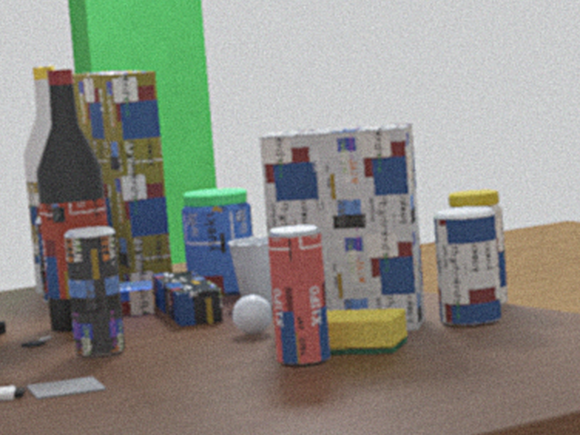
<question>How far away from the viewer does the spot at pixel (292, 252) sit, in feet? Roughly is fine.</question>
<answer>roughly 6 feet</answer>
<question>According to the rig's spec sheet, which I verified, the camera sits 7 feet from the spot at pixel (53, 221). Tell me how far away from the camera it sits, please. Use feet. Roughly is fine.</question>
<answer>7 feet</answer>
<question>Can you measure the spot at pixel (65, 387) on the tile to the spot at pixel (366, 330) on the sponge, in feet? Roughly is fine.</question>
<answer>roughly 1 foot</answer>
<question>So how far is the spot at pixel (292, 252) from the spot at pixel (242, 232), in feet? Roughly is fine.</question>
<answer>roughly 2 feet</answer>
